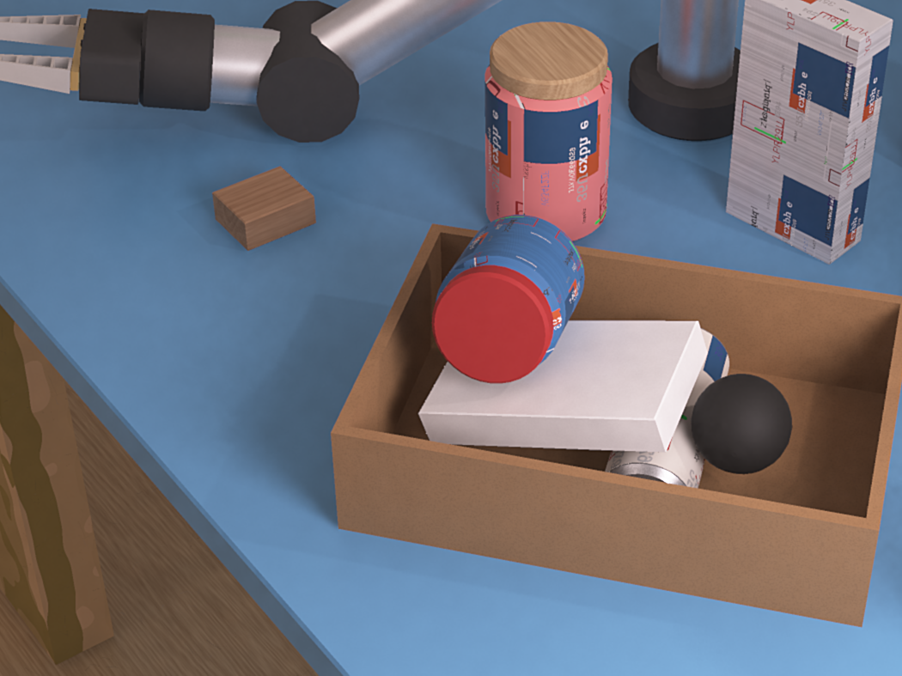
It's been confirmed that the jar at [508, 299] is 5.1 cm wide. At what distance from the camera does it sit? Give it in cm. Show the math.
Real span ~ 5.1 cm (as stated)
Edge pixels: (451, 269), (563, 328)
Apparent span = sqrt((563 - 451)**2 + (328 - 269)**2) = 127 px
Focal length ~ 1920 px
Distance from the camera = focal length * real span / apparent span = 1920 * 5.1 / 127 = 77.1 cm
